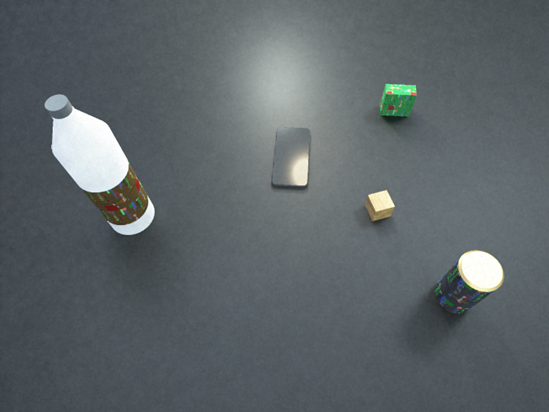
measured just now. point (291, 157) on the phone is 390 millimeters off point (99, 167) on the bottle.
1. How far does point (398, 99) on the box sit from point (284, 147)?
I get 265 millimeters.
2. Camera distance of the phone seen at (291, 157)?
Depth: 857 millimeters.
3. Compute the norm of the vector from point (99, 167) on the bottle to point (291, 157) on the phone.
It comes to 390 millimeters.
